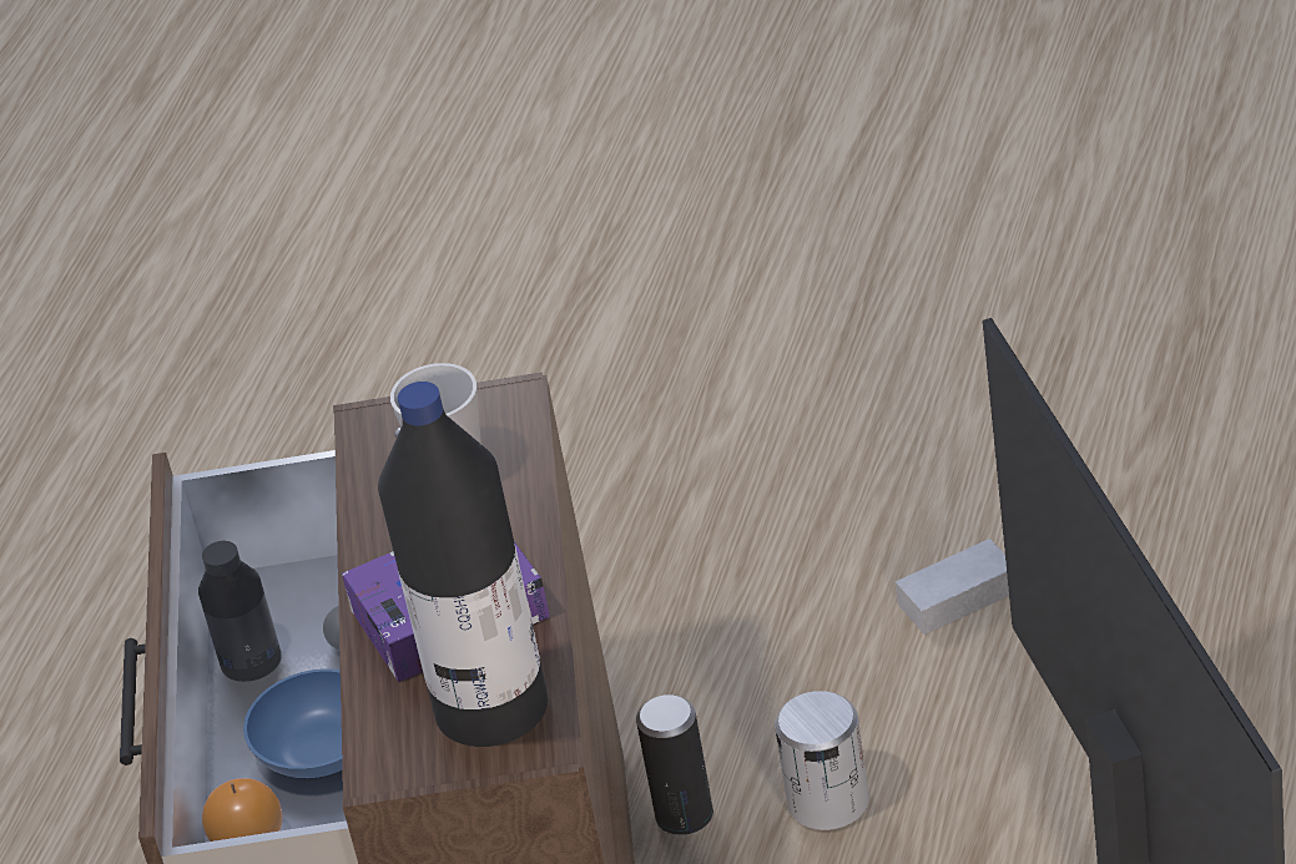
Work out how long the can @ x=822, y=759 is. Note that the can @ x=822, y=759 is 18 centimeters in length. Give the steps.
True size ~ 18.0 cm (as stated)
So the length is 18.0 cm.
